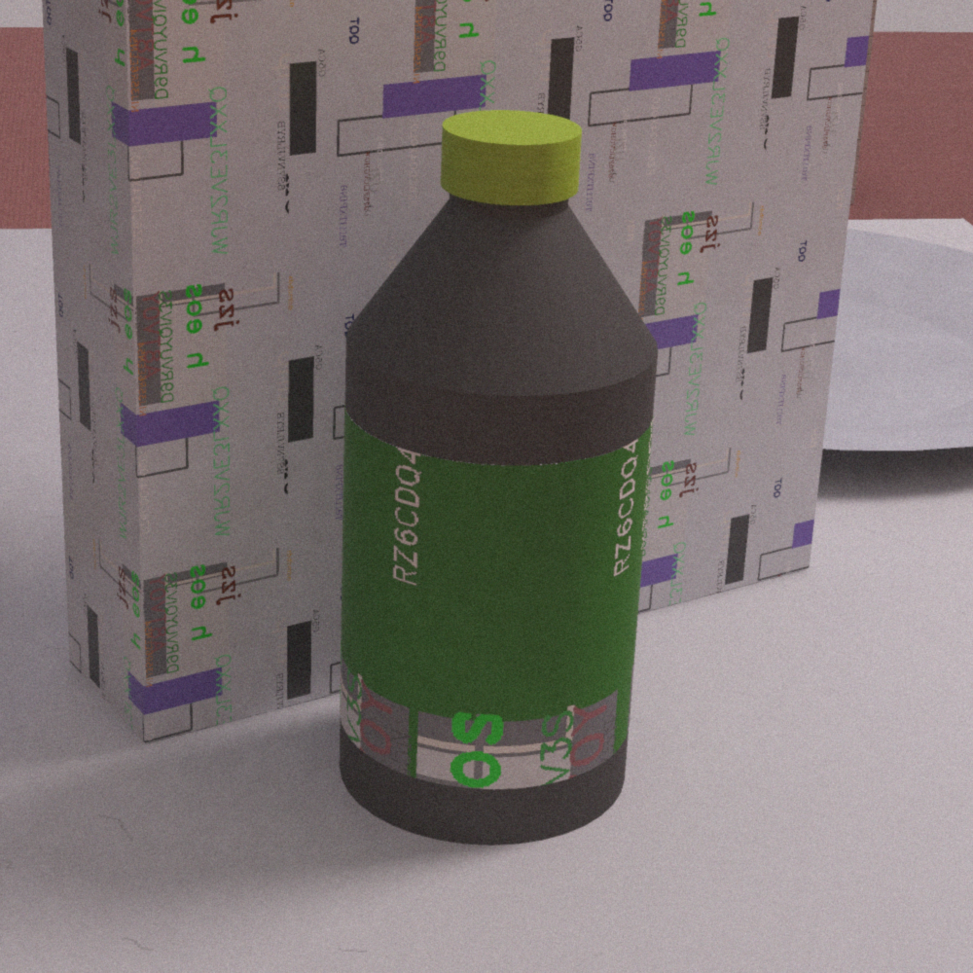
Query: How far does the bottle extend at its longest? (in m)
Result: 0.166
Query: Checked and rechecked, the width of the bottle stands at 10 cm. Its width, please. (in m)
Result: 0.1
